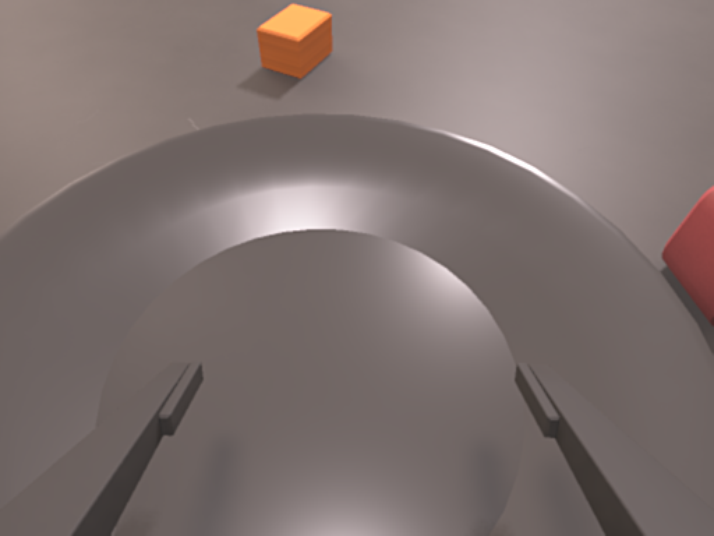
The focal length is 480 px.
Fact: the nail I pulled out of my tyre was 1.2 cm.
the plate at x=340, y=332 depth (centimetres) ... 14.2
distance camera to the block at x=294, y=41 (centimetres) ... 22.4
